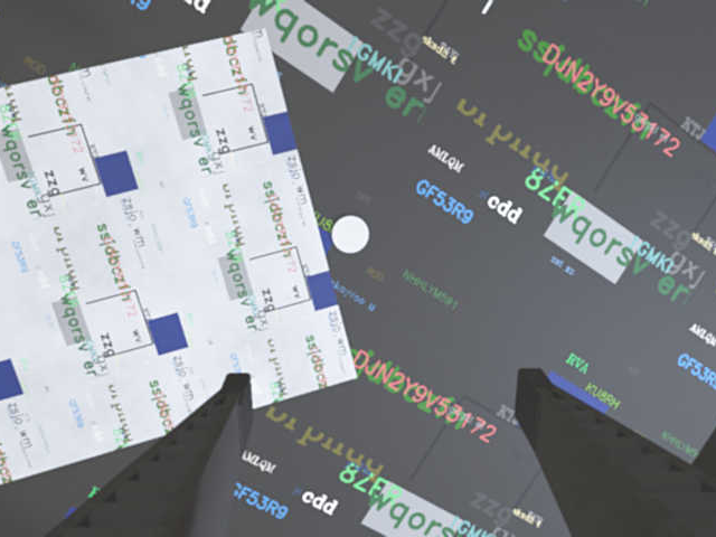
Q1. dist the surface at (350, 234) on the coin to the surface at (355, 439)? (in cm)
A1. The direct distance between the surface at (350, 234) on the coin and the surface at (355, 439) works out to 12.9 cm.

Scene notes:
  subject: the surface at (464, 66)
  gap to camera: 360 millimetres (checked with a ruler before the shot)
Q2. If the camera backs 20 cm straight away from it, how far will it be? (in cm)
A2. That would be 56 cm.

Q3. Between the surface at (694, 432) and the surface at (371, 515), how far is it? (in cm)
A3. The 3D distance between the surface at (371, 515) and the surface at (694, 432) comes to 25.3 cm.

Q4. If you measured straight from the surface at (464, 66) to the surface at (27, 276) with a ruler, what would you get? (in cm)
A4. Straight-line distance, the surface at (464, 66) to the surface at (27, 276): 30.3 cm.

